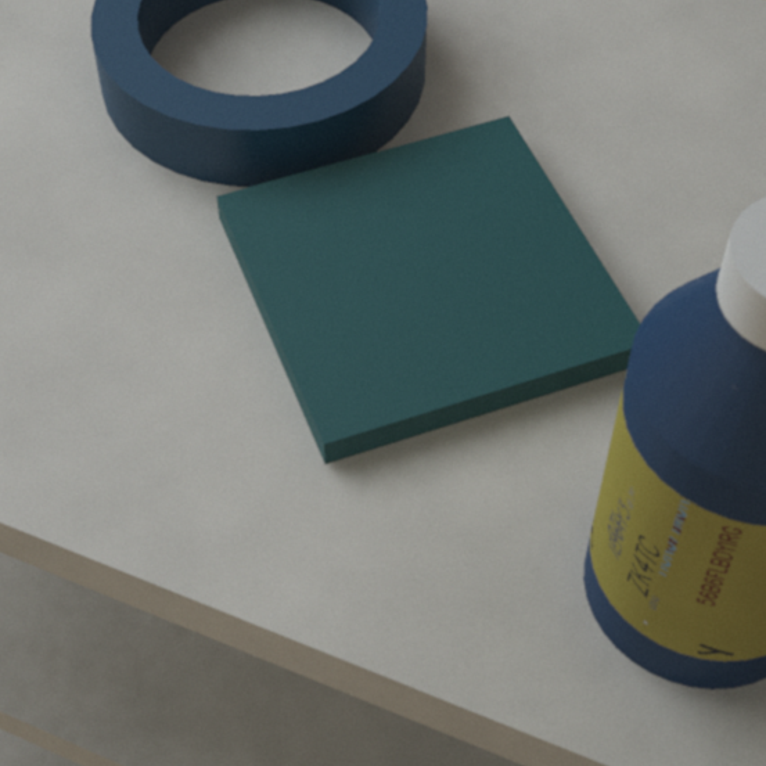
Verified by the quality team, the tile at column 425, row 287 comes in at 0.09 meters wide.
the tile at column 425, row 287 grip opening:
0.09 meters
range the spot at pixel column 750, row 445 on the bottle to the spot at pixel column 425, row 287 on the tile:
0.14 meters
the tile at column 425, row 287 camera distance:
0.4 meters
